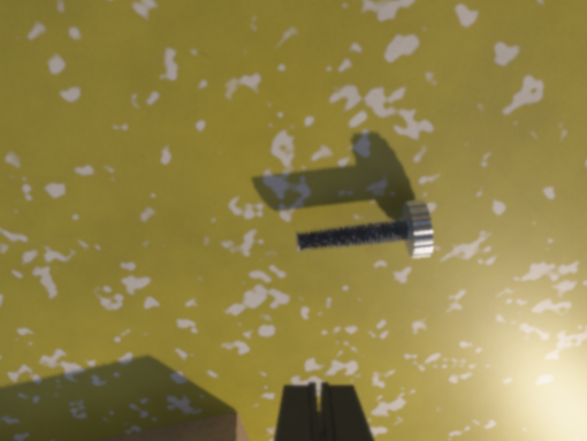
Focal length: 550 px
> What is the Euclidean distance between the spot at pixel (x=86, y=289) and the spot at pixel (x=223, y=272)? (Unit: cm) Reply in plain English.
Straight-line distance, the spot at pixel (x=86, y=289) to the spot at pixel (x=223, y=272): 5.3 centimetres.
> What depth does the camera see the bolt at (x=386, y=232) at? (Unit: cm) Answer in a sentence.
The camera sees the bolt at (x=386, y=232) at a depth of 18.4 centimetres.
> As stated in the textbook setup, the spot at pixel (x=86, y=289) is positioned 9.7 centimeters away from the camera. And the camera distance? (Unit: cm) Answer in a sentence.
The distance from the camera to the spot at pixel (x=86, y=289) is 9.7 centimetres.
